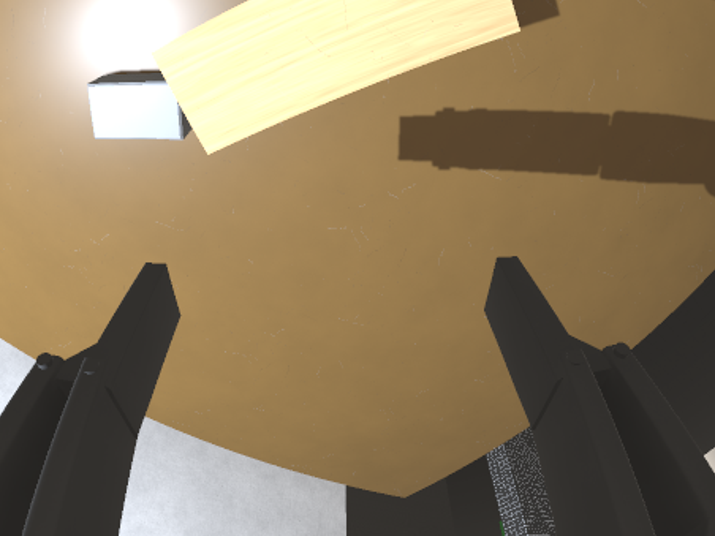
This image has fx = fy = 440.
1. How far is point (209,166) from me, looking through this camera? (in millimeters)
262 millimetres.
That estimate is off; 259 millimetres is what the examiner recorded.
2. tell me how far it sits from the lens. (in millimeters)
259 millimetres.
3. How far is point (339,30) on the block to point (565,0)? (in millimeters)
154 millimetres.
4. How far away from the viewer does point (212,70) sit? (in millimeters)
163 millimetres.
